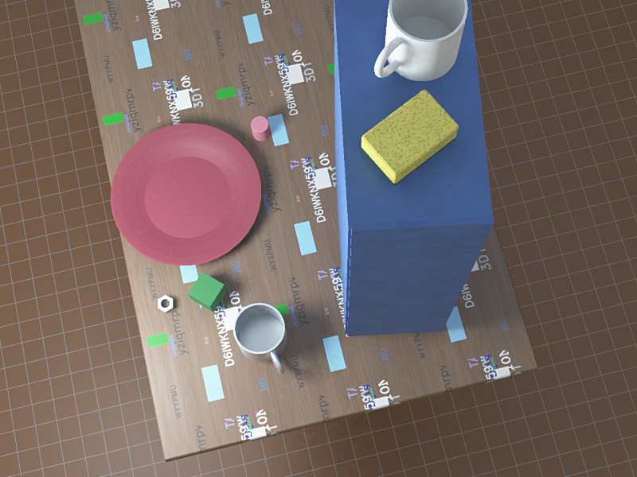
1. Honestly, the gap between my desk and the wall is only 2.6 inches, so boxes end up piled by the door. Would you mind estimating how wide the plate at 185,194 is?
10.4 inches
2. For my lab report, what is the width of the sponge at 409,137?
2.6 inches
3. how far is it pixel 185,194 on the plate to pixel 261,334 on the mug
11.4 inches
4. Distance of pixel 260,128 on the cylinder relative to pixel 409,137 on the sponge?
27.5 inches
